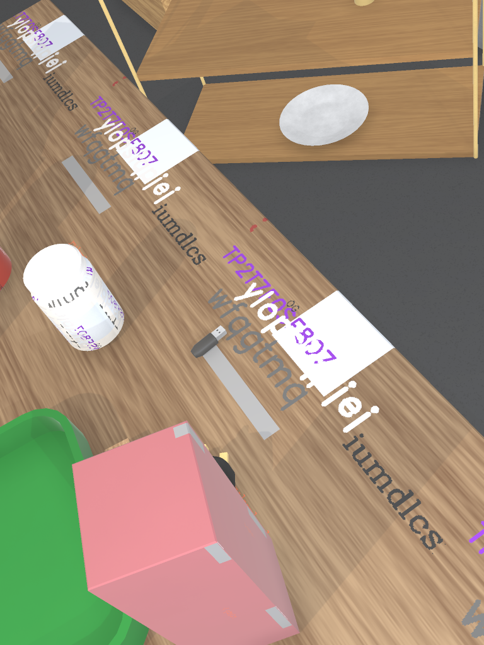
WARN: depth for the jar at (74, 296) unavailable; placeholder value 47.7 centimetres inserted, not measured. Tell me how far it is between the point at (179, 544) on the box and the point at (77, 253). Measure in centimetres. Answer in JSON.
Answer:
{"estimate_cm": 35.6}
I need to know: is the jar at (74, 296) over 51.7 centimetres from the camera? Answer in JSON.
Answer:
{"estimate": true}
